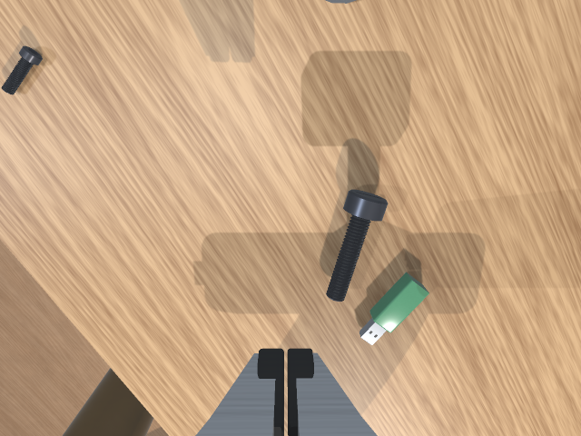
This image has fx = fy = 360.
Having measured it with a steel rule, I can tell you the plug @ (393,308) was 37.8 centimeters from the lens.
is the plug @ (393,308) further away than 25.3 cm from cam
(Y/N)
Y.
